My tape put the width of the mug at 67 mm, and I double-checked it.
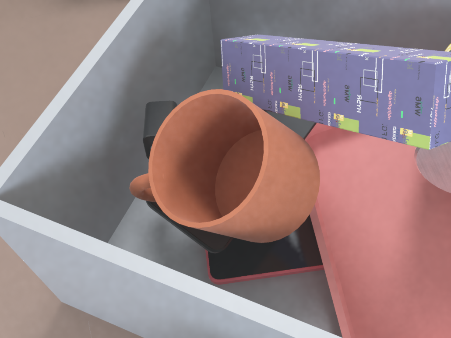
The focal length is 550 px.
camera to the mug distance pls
347 mm
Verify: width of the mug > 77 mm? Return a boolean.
false
